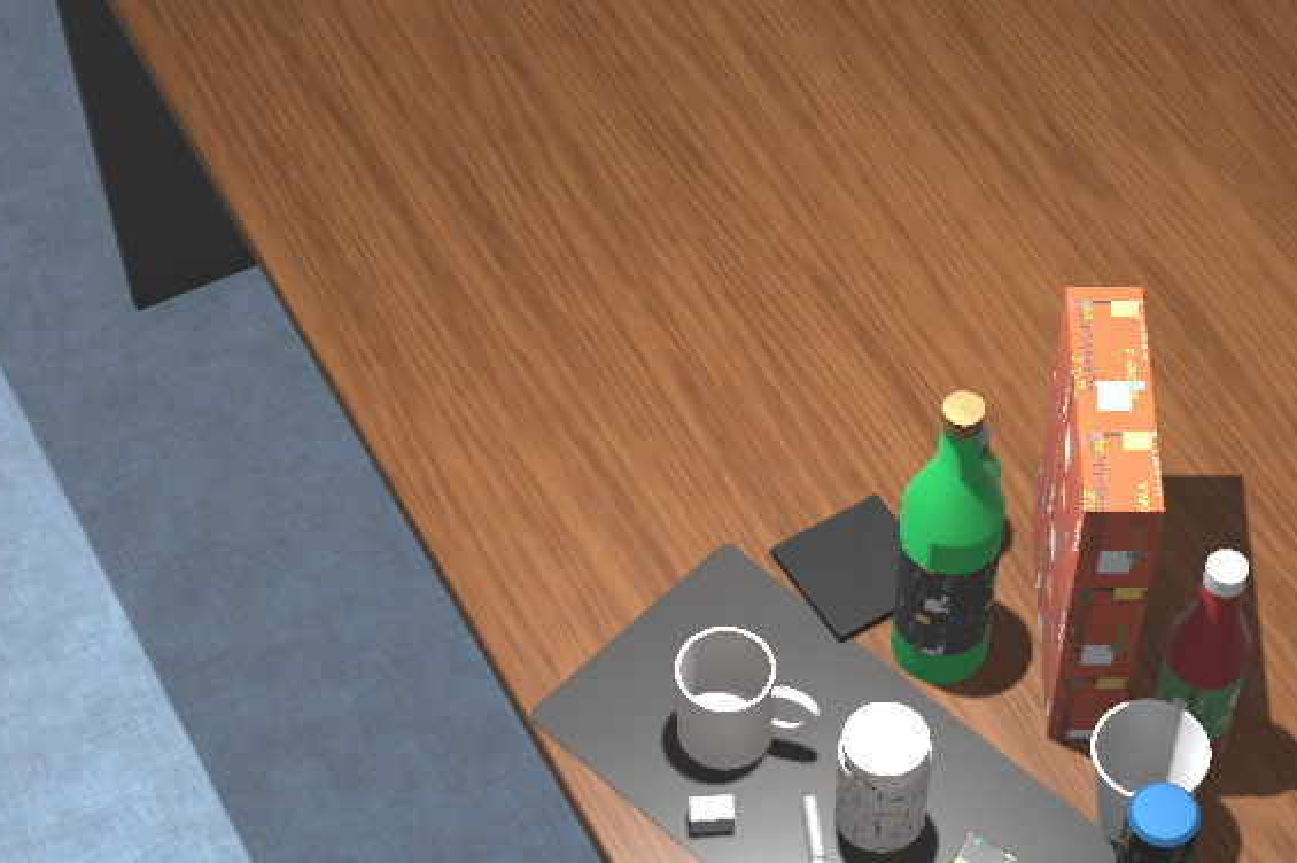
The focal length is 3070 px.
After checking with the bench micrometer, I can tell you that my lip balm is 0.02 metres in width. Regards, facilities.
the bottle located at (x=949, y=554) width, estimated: 0.07 metres.
